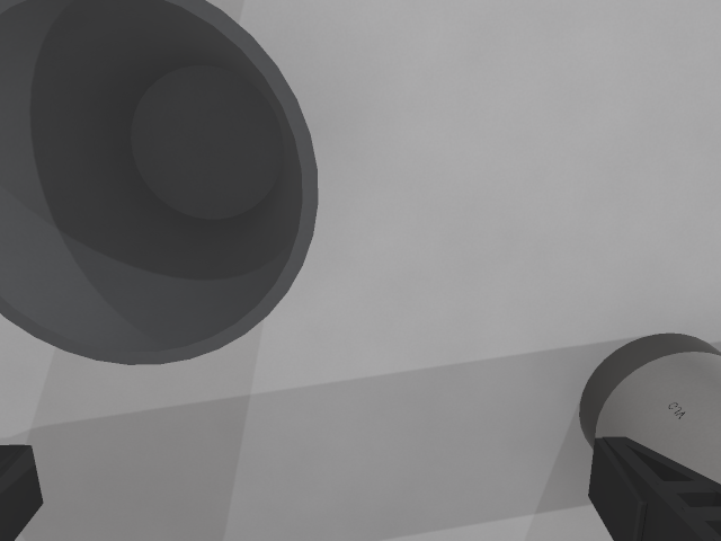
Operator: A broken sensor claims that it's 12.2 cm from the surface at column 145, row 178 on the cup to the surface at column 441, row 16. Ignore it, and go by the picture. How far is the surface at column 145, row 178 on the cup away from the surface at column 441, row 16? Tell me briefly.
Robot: The distance is about 10.2 cm.
